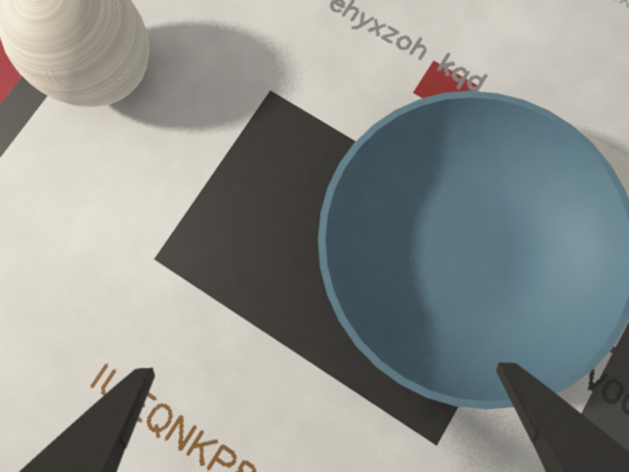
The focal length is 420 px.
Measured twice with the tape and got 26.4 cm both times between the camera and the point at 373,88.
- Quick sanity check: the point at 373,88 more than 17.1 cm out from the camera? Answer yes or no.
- Yes.
